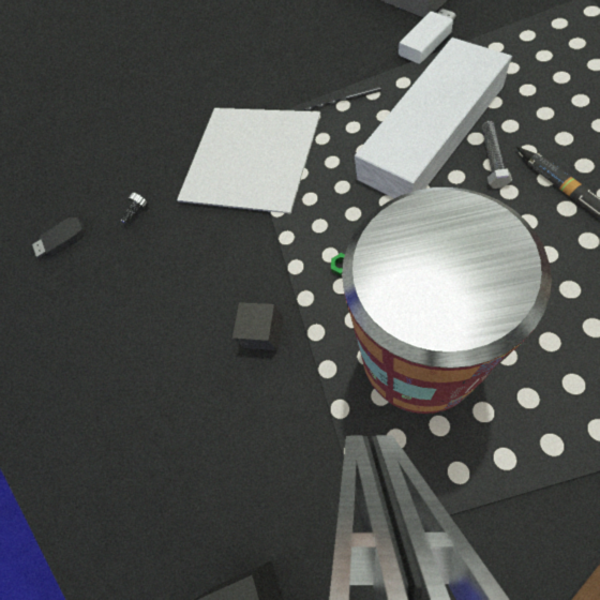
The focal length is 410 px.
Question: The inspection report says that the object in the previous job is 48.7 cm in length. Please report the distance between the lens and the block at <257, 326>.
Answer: 25.1 cm.

